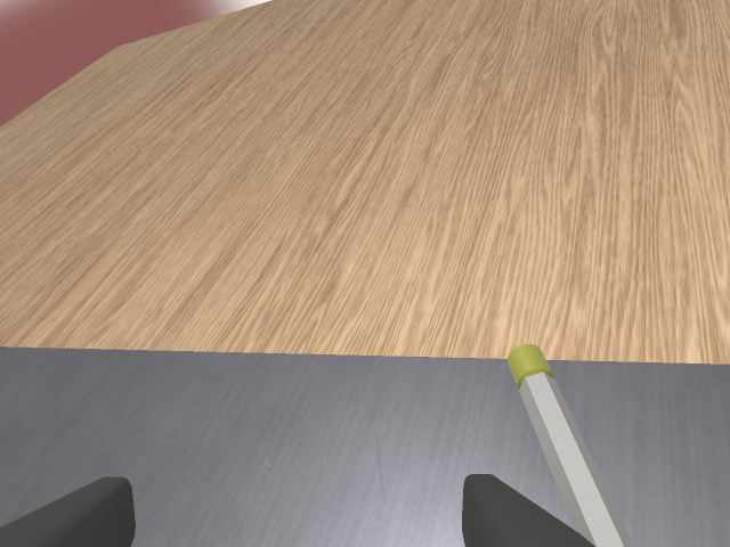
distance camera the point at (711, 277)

114.4 cm

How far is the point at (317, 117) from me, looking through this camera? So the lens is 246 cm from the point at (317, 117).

246 cm

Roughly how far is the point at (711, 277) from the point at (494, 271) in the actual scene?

43.1 cm

